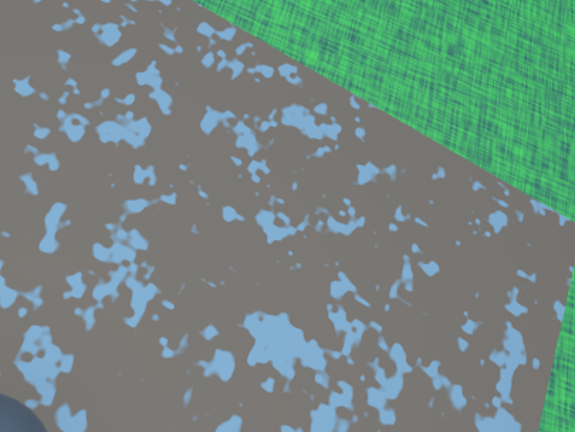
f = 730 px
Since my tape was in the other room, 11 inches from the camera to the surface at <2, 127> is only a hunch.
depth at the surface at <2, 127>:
9 inches
